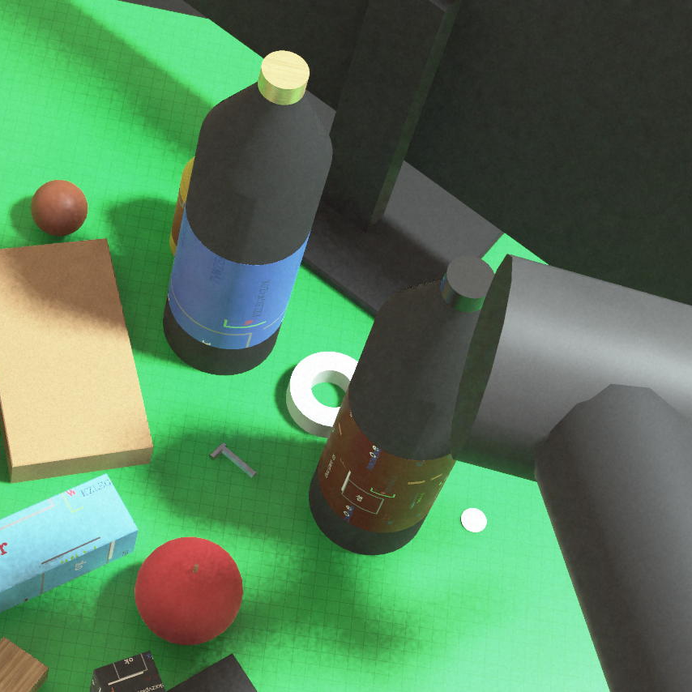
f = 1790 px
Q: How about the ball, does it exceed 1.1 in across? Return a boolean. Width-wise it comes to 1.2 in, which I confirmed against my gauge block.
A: true
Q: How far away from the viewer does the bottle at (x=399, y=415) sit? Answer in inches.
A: roughly 32.2 in
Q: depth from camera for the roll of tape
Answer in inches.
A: roughly 38.4 in
